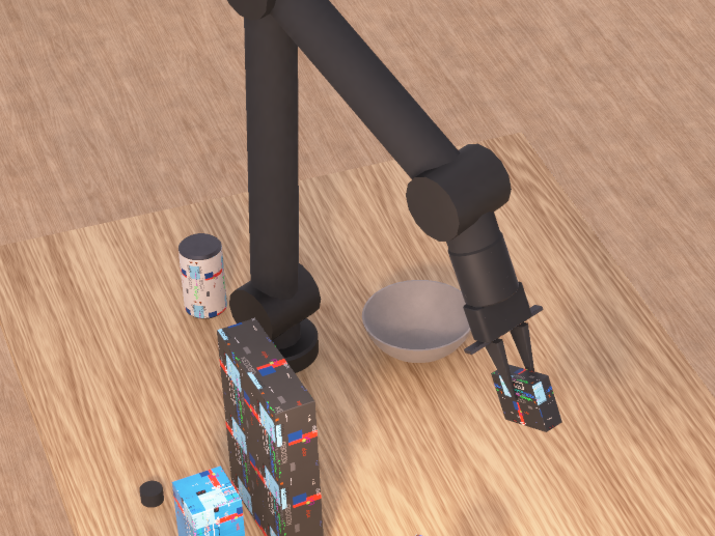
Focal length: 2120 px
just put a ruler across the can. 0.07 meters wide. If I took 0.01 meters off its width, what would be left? 0.06 meters
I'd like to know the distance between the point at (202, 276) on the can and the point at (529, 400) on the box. About 0.74 meters
